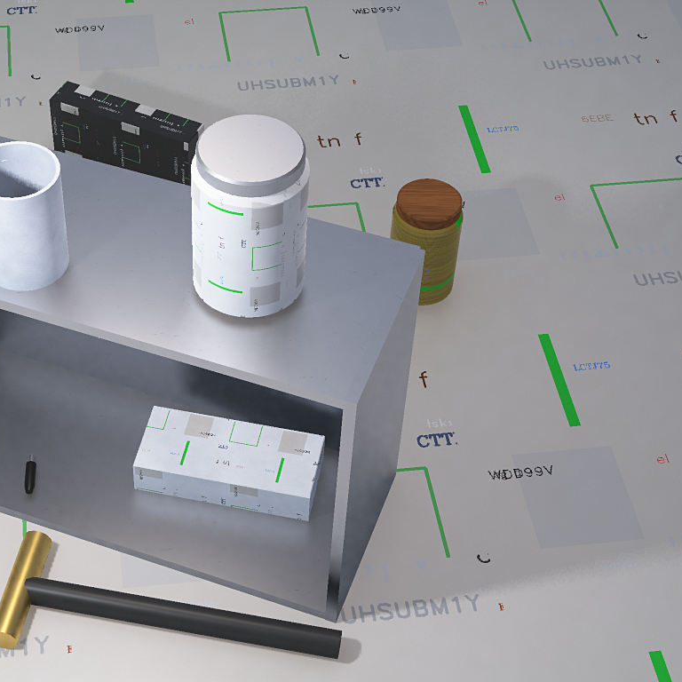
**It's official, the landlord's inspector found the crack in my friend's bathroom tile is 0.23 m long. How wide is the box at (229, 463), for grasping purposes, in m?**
0.08

